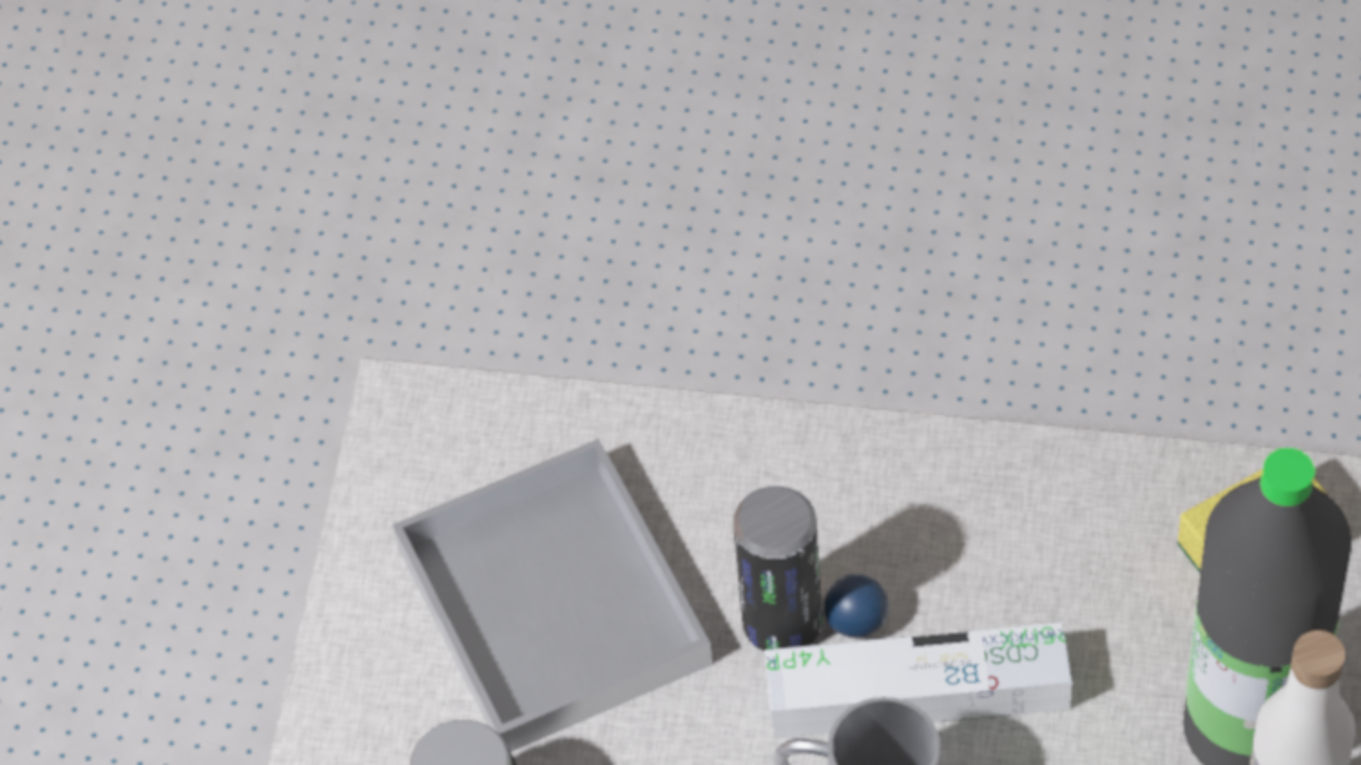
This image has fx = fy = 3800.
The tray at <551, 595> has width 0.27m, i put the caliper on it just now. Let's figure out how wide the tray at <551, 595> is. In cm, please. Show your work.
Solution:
True size = 27.0 cm, as given
No estimate is needed, so the answer is 27.0 cm.
